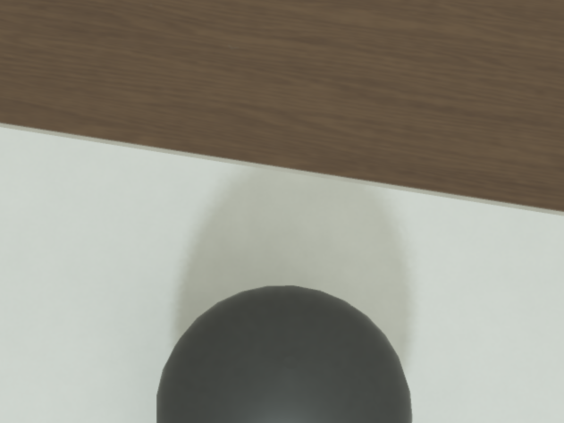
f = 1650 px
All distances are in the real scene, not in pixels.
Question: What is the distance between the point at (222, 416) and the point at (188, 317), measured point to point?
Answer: 48 mm.

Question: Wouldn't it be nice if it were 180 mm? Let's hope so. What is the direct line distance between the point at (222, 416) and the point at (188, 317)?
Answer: 48 mm.

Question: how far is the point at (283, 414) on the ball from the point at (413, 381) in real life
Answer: 50 mm.

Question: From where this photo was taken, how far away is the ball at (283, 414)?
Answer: 238 mm.

